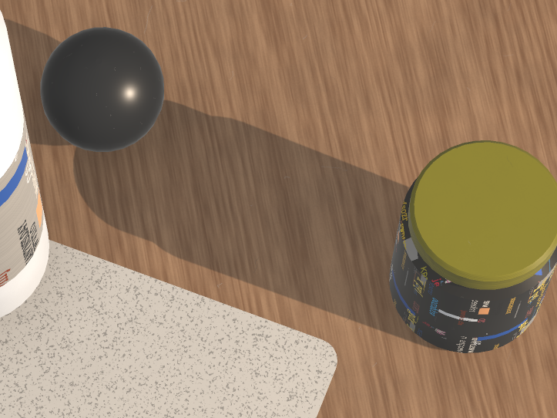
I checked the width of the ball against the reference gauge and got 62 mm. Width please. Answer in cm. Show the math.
Actual size ≈ 6.2 cm (given)
There's nothing to calculate: the width is 6.2 cm.
